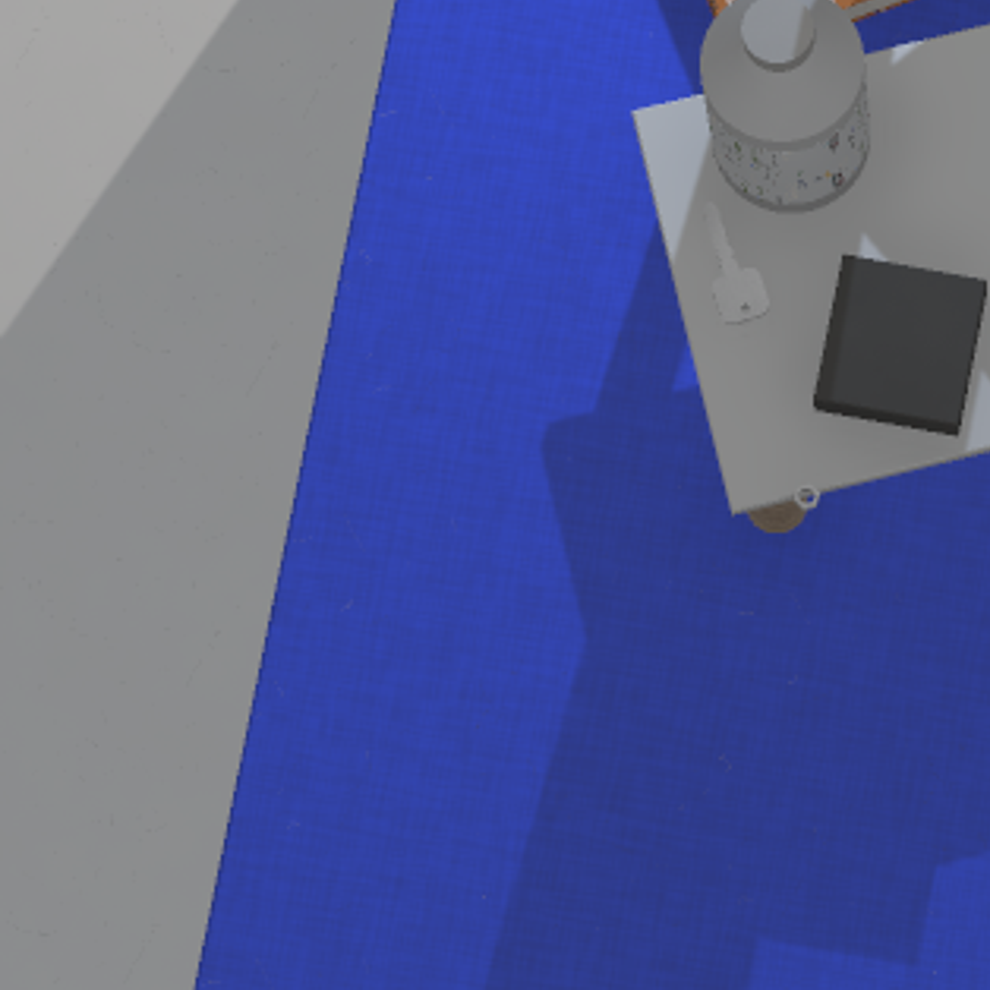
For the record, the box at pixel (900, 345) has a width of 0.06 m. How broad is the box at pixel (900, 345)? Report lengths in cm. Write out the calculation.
True size = 6.0 cm (from the question)
Answer: 6.0 cm
